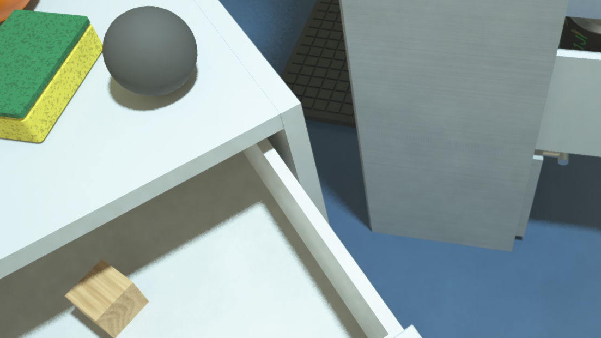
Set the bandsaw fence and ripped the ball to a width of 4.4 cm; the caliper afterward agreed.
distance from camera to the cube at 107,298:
32.8 cm
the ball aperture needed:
4.4 cm
